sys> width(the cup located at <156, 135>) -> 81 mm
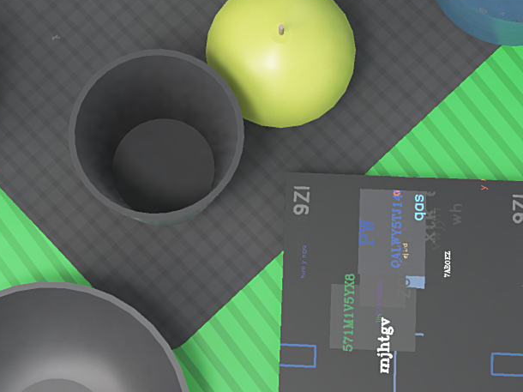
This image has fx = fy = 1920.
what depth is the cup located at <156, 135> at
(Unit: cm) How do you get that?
Real size = 8.1 cm (given)
Edges: (79, 96), (234, 173)
Apparent size = sqrt((234 - 79)**2 + (173 - 96)**2) = 173 px
Depth = focal length * real size / apparent size = 1920 * 8.1 / 173 = 89.9 cm
